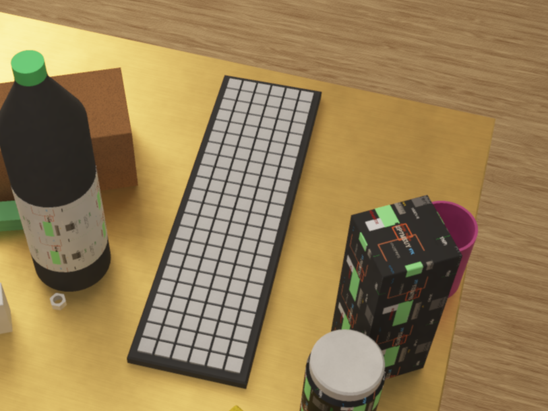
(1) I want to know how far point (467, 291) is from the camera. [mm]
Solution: 2013
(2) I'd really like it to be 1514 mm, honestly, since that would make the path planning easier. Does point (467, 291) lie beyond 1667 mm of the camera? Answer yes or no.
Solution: Yes.
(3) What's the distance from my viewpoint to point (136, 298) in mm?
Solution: 1059
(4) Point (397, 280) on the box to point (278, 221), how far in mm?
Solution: 286
